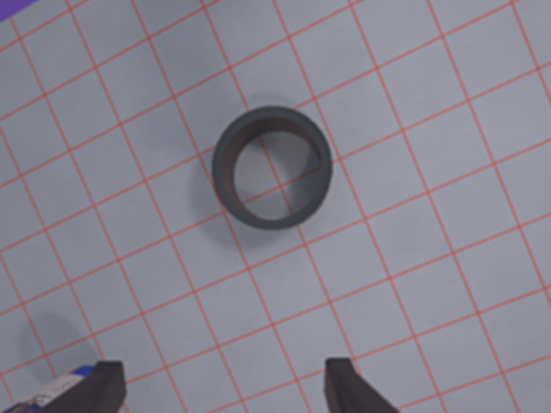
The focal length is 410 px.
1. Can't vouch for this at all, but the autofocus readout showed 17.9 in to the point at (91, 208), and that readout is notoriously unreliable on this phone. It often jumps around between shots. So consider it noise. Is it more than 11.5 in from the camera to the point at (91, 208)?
yes
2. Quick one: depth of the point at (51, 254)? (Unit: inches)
15.1 in
